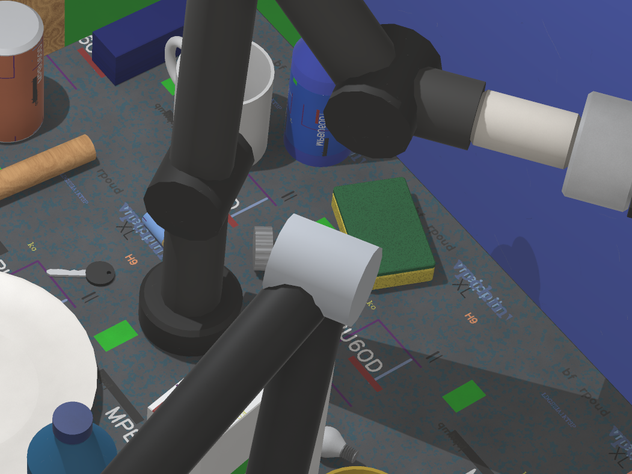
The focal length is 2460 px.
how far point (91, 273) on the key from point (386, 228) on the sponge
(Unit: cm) 26 centimeters
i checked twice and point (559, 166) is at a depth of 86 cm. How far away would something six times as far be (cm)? 516 centimeters
